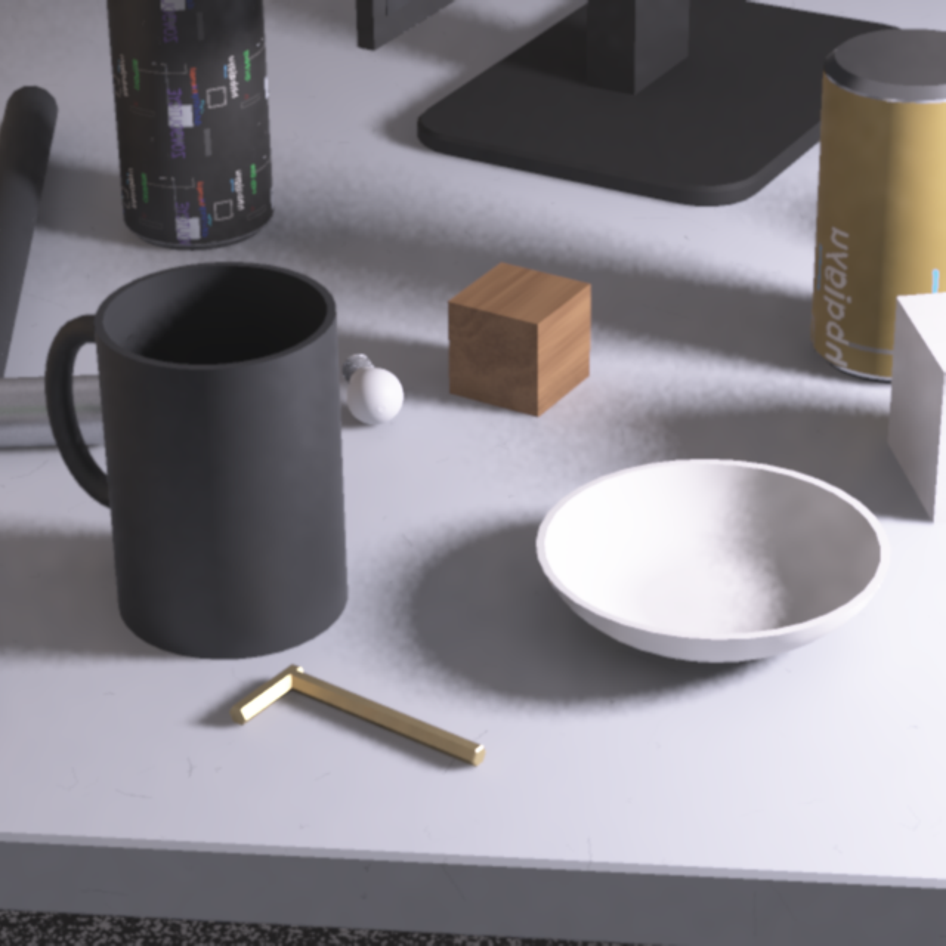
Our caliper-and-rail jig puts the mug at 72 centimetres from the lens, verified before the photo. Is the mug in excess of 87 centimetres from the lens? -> No
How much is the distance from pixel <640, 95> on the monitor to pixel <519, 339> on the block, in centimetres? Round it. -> 23
